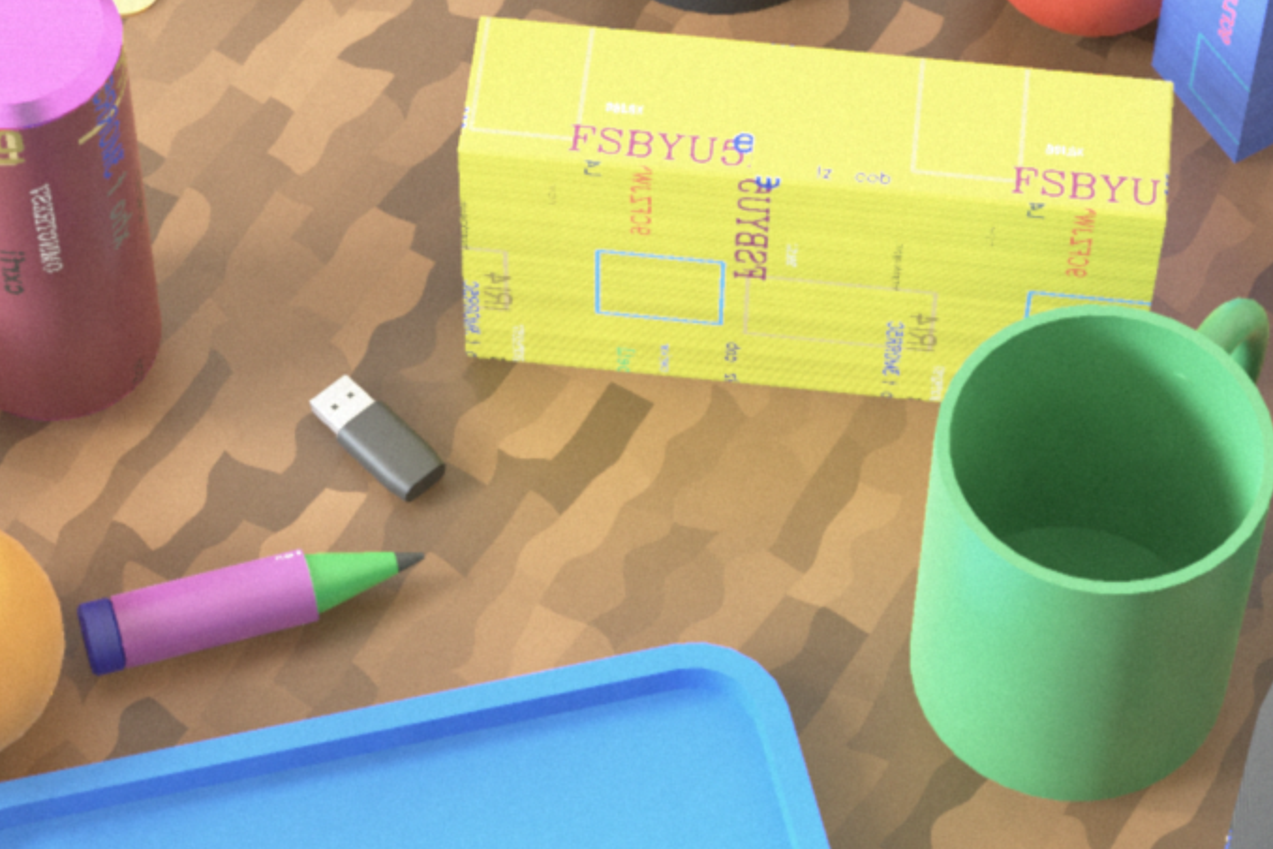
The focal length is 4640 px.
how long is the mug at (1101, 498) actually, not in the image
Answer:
124 mm
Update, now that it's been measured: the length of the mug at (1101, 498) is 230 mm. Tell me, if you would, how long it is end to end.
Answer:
230 mm
